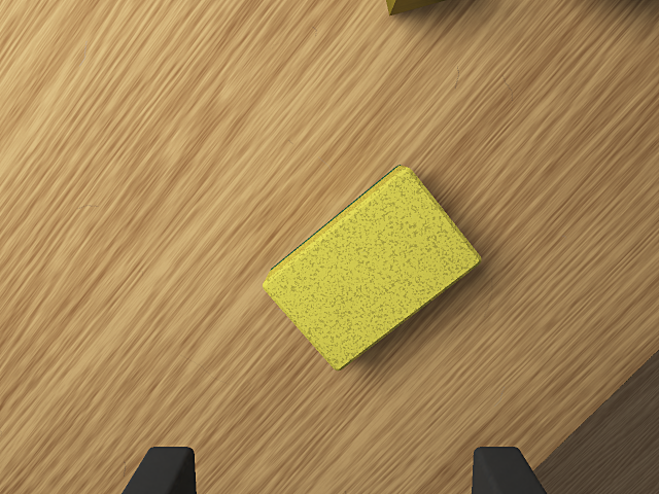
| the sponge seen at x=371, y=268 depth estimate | 28 centimetres |
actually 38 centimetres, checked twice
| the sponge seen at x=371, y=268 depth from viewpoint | 38 centimetres |
